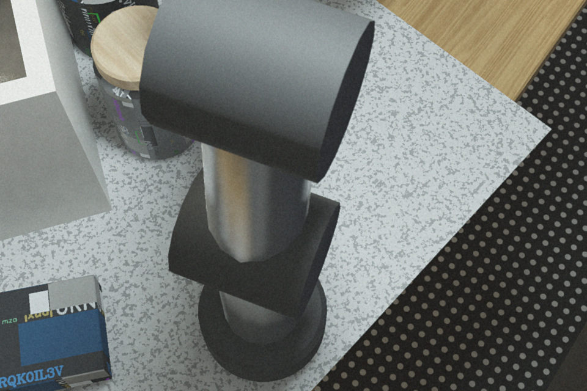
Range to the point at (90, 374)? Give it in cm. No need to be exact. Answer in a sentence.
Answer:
The z-distance from the camera to the point at (90, 374) is 56 cm.
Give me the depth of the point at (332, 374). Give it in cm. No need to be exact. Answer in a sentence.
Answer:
The z-distance from the camera to the point at (332, 374) is 145 cm.
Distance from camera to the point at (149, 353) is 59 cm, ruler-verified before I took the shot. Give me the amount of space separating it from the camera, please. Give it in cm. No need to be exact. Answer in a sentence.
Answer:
The z-distance from the camera to the point at (149, 353) is 59 cm.
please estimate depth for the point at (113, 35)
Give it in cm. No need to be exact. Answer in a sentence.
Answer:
The point at (113, 35) sits 56 cm from the camera.
